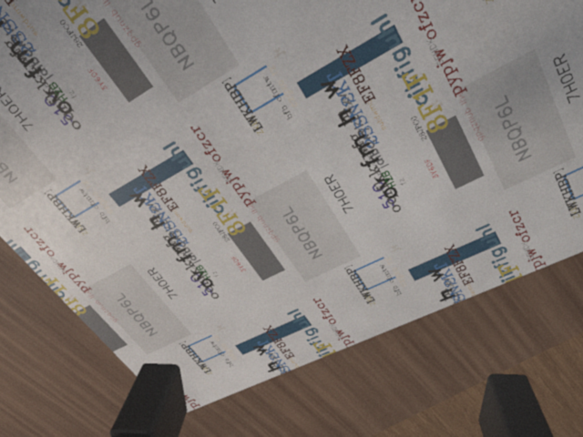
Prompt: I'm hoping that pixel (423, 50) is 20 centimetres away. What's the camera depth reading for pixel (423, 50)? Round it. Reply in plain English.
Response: 18 centimetres from the camera.

